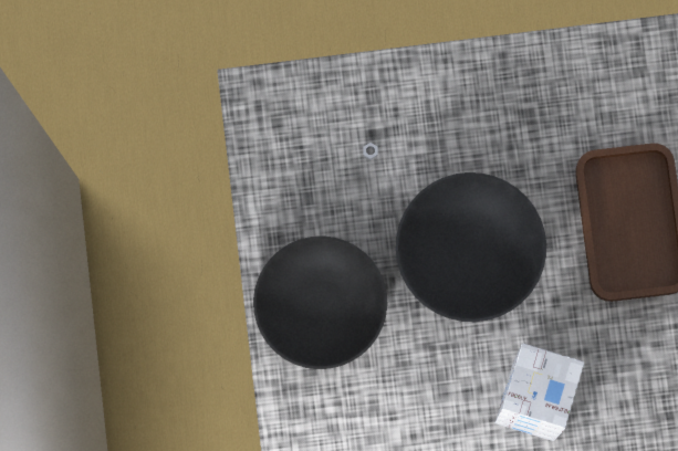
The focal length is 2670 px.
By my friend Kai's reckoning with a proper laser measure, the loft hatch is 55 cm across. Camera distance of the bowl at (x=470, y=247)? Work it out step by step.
Physical size ≈ 16.6 cm
Edge pixels: (396, 247), (545, 247)
Size in the image = 545 − 396 = 149 px
Depth = focal length × physical size ÷ size in the image = 2670 × 16.6 ÷ 149 = 297.5 cm
